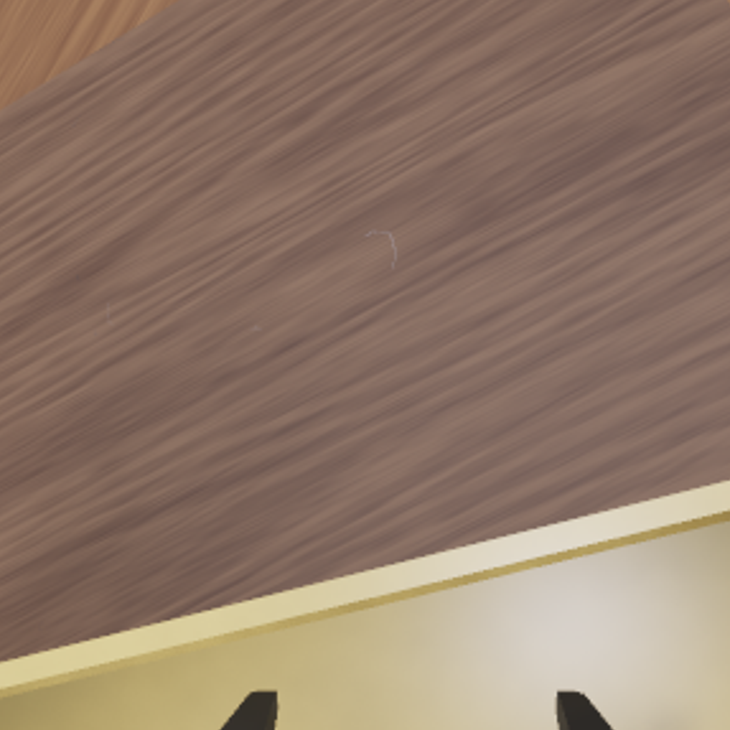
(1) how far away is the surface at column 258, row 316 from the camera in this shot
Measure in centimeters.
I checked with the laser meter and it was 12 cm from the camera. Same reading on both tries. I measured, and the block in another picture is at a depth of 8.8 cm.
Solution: 12 cm
